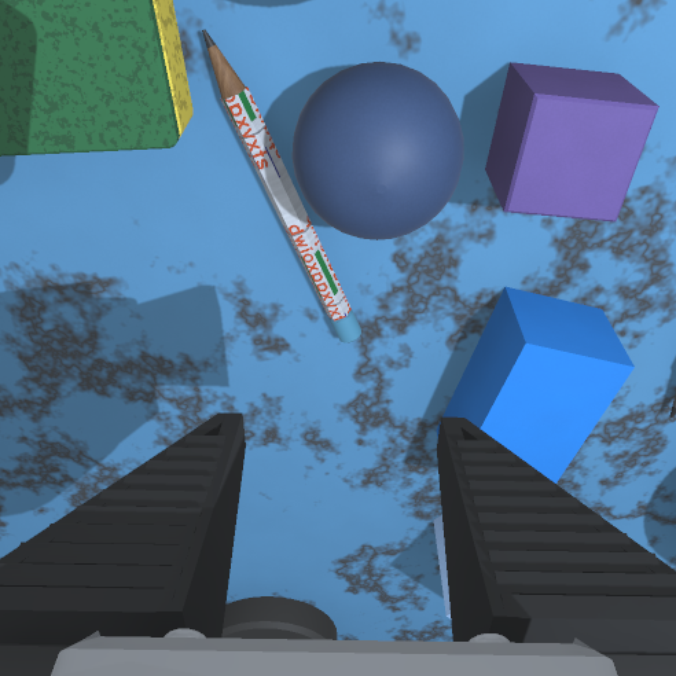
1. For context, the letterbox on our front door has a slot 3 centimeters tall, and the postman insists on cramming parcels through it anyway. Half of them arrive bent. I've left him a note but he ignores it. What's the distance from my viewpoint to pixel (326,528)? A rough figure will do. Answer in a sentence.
Relative to the camera, pixel (326,528) sits at a depth of 38 centimeters.
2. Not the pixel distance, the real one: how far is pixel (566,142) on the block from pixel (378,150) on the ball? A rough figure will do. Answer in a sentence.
As the crow flies, pixel (566,142) on the block to pixel (378,150) on the ball is 6 centimeters.
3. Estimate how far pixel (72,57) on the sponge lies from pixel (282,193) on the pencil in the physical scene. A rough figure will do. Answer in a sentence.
The straight-line distance between pixel (282,193) on the pencil and pixel (72,57) on the sponge is 8 centimeters.
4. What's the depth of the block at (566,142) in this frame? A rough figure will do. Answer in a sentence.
The block at (566,142) has a depth from the camera of 20 centimeters.
